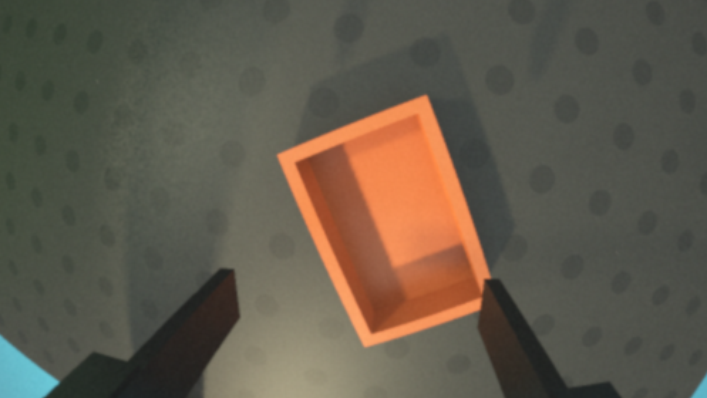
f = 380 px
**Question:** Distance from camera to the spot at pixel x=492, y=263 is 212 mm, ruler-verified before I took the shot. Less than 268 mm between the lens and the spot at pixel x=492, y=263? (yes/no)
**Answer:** yes

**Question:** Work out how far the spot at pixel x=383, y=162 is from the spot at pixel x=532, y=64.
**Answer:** roughly 100 mm

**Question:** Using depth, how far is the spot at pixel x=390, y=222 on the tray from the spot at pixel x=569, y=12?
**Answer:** roughly 160 mm

